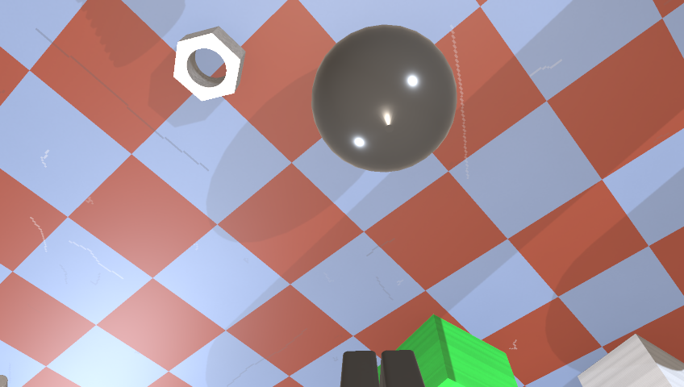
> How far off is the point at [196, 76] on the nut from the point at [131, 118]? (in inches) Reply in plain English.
The 3D distance between the point at [196, 76] on the nut and the point at [131, 118] comes to 1.3 inches.
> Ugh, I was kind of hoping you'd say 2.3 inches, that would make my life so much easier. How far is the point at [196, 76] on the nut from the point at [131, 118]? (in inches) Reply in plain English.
The 3D distance between the point at [196, 76] on the nut and the point at [131, 118] comes to 1.3 inches.
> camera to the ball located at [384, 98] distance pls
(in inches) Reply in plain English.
The camera sees the ball located at [384, 98] at a depth of 4.9 inches.
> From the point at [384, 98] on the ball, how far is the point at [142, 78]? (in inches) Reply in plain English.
Measured point to point, the point at [384, 98] on the ball and the point at [142, 78] are 3.5 inches apart.
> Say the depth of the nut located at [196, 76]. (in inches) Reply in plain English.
Measured from the camera, the nut located at [196, 76] is 6.2 inches away.
